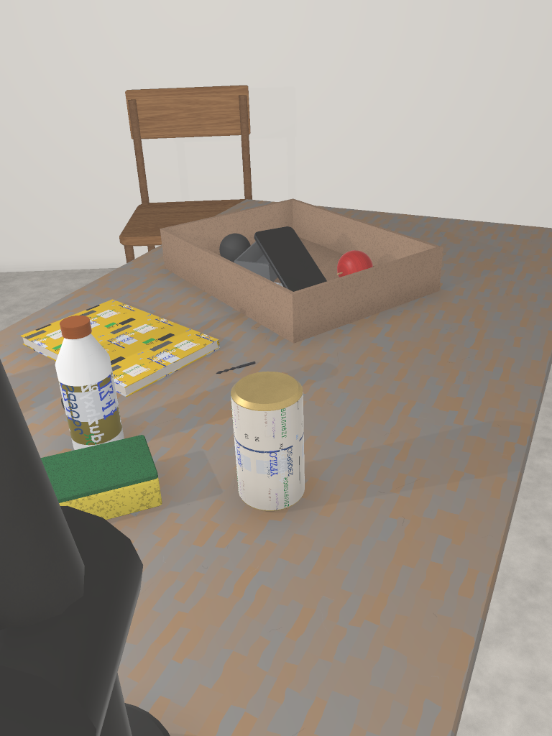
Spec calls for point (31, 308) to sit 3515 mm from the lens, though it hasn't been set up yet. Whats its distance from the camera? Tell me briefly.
The camera is 2804 mm from point (31, 308).

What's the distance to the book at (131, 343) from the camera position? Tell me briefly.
Somewhere near 934 mm.

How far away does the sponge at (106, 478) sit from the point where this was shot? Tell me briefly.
Its depth is about 630 mm.

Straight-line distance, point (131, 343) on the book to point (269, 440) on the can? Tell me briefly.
The distance is about 404 mm.

